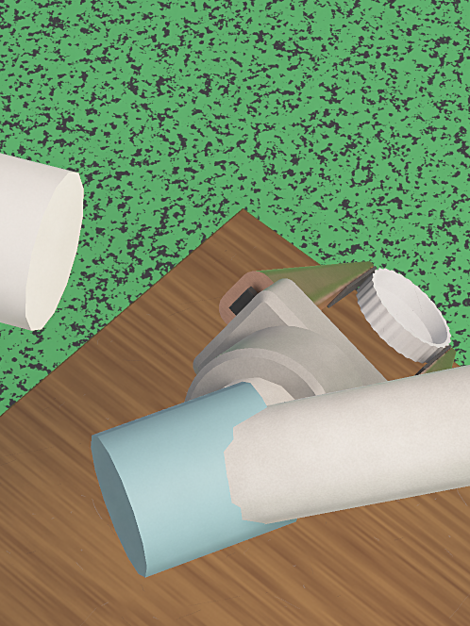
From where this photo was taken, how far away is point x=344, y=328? 173.2 cm
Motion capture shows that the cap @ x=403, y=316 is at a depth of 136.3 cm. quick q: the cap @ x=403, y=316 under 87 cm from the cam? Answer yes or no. no
